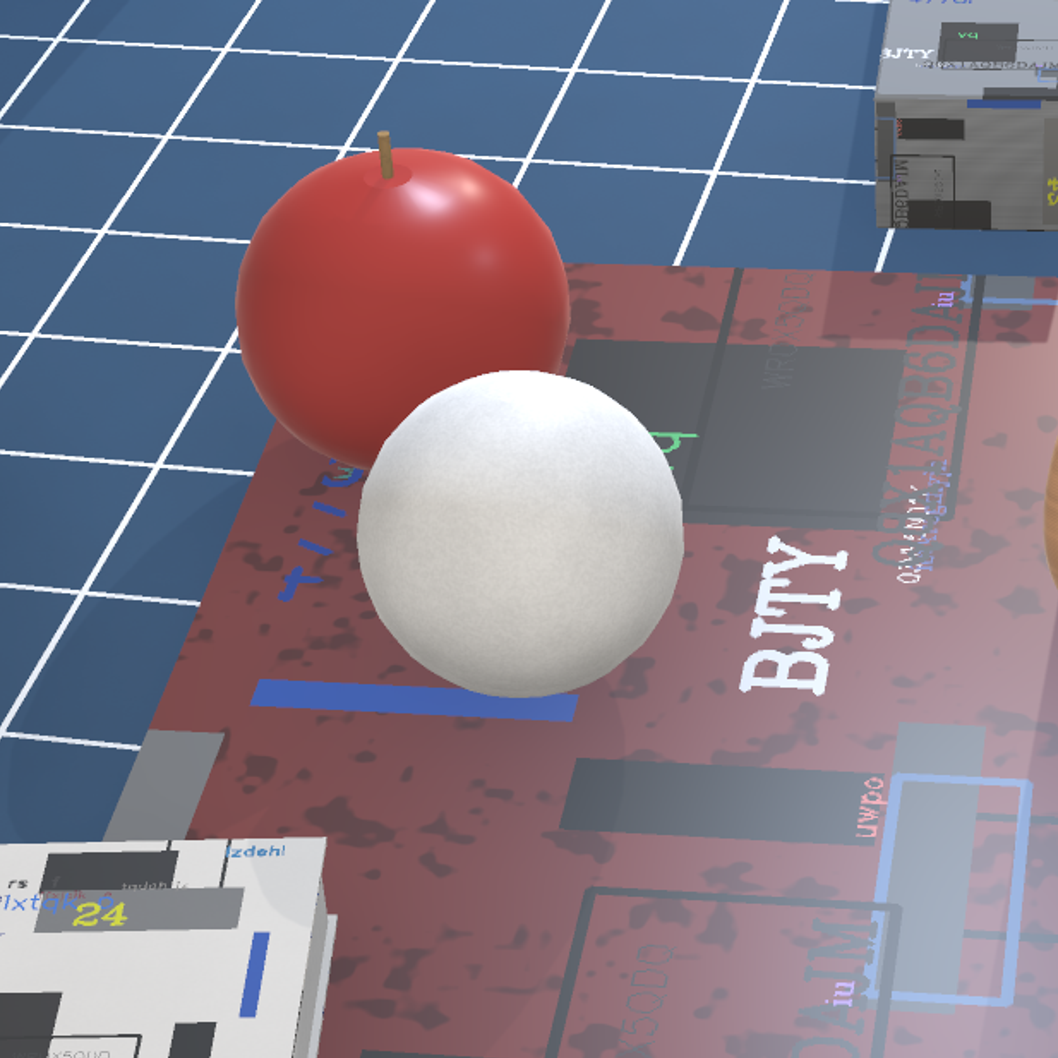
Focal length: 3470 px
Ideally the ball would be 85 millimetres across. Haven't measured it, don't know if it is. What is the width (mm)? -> My estimate is 63 millimeters.
